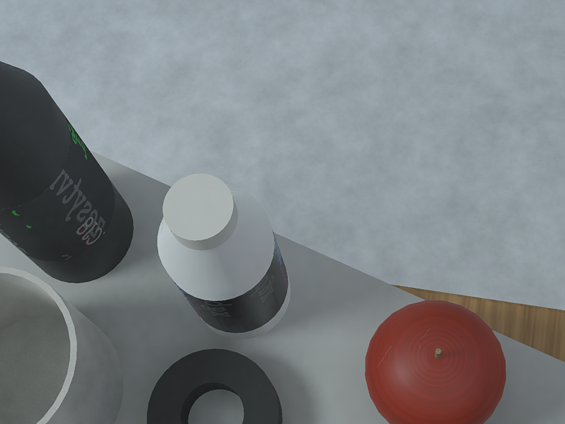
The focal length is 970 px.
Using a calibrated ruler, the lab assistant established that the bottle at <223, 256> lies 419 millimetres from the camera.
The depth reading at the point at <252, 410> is 482 millimetres.
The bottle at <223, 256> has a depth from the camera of 419 millimetres.
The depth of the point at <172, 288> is 530 millimetres.
